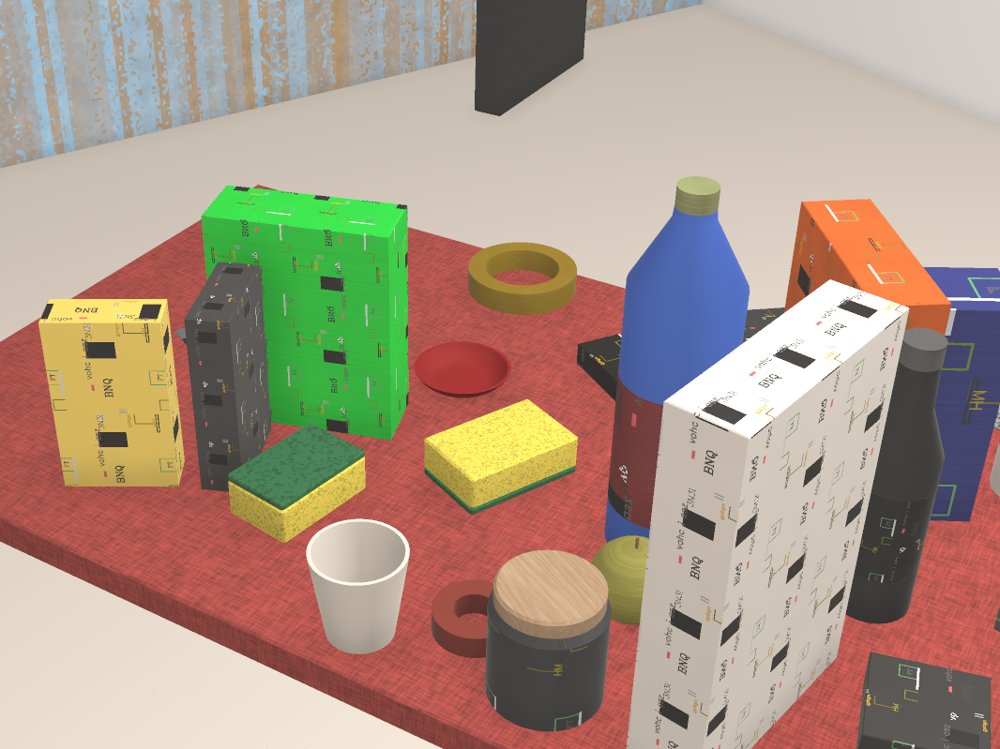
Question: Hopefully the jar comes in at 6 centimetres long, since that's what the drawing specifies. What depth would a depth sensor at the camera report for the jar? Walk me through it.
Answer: Actual size ~ 12.1 cm
Edges: (545, 730), (551, 551)
Apparent size = sqrt((551 - 545)**2 + (730 - 551)**2) = 179 px
Focal length ~ 1470 px
Distance from the camera = focal length * actual size / apparent size = 1470 * 12.1 / 179 = 99.4 cm
